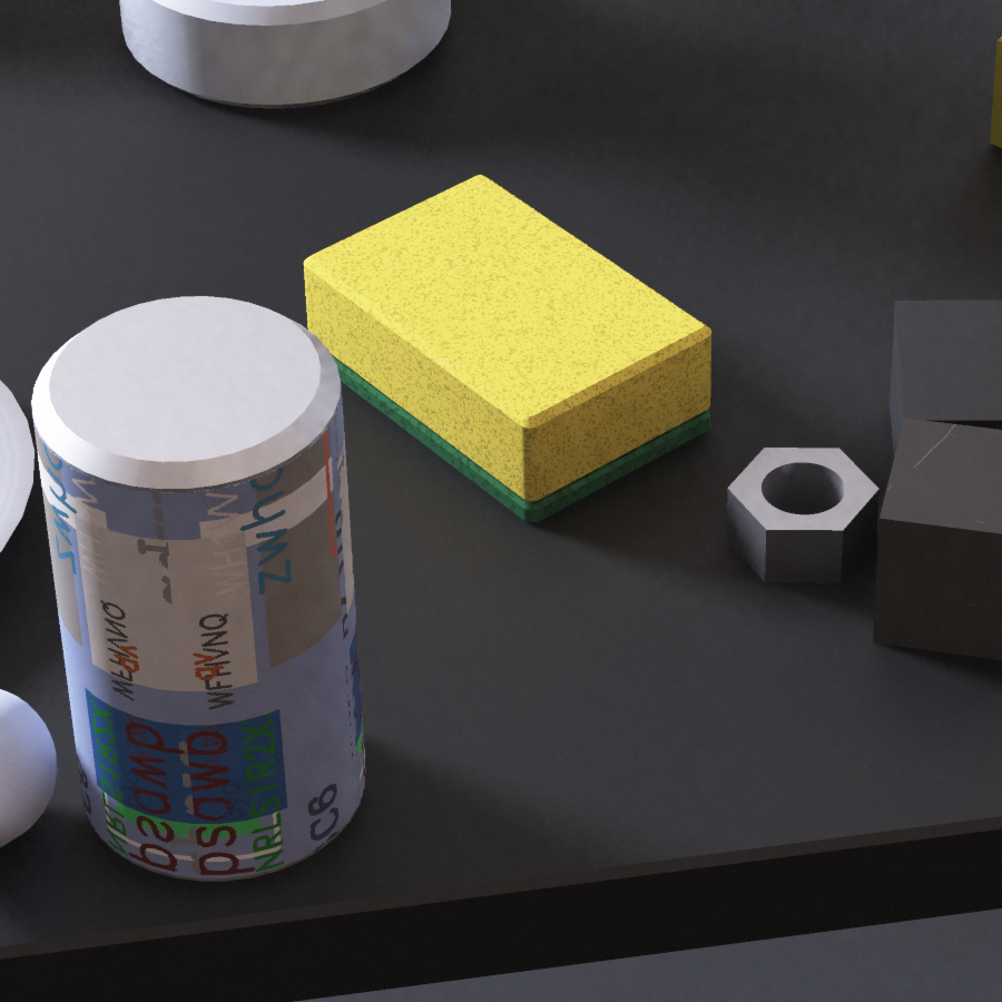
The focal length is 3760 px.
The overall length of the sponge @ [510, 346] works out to 10 centimeters.
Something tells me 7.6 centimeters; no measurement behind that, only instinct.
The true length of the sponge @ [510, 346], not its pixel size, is 10 centimeters.
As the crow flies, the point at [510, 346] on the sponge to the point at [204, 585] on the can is 18.1 centimeters.
